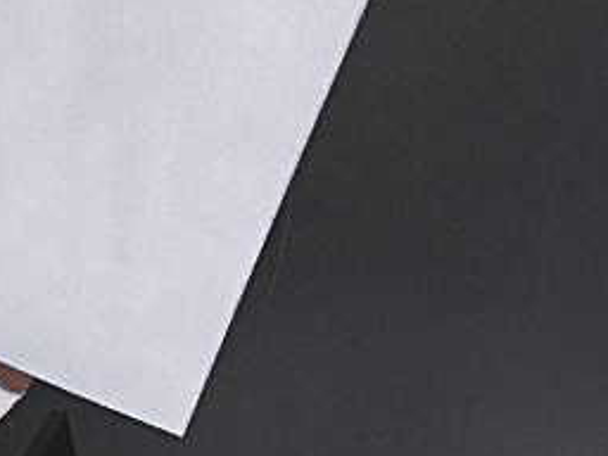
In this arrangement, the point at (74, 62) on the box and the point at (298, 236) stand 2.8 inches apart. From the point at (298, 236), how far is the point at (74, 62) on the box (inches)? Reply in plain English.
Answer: In the real scene, the point at (74, 62) on the box and the point at (298, 236) are separated by 2.8 inches, point to point.
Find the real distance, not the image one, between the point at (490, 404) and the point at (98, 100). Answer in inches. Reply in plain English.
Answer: As the crow flies, the point at (490, 404) to the point at (98, 100) is 5.2 inches.
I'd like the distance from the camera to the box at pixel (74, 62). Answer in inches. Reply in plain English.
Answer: The box at pixel (74, 62) sits 5.7 inches from the camera.
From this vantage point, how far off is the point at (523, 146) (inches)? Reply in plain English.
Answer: The scene depth at the point at (523, 146) is 6.9 inches.
